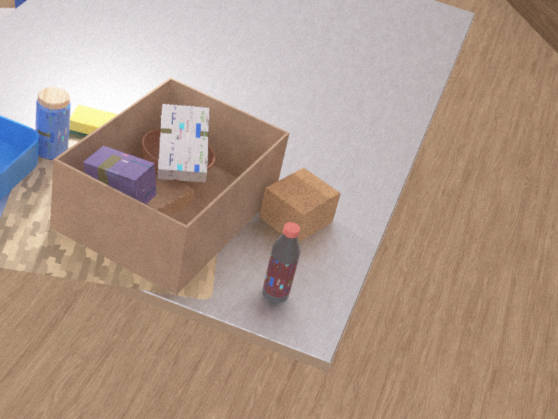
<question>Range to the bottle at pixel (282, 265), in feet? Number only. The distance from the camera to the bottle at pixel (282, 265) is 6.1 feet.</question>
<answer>6.1</answer>
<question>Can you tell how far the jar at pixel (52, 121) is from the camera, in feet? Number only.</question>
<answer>6.8</answer>
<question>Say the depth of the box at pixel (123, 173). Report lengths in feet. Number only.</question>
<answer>6.1</answer>
